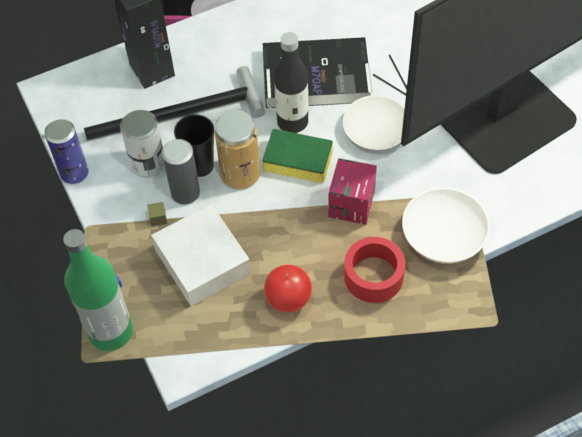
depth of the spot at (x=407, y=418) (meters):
2.35
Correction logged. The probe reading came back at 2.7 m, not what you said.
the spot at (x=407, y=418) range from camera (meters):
2.7
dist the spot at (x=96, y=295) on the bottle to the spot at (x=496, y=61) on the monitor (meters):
0.88
